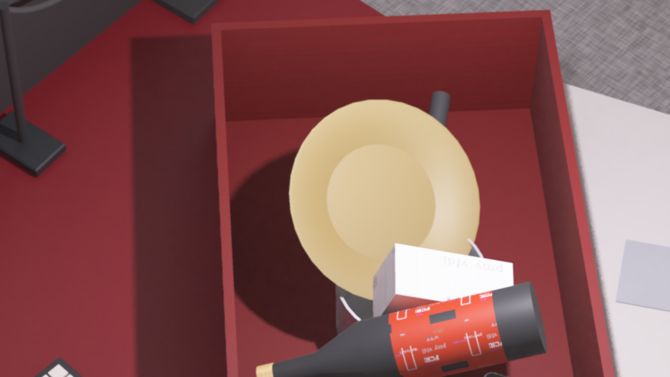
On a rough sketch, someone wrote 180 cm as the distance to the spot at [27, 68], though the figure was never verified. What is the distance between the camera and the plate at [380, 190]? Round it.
245 cm.
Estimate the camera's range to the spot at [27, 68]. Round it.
269 cm.
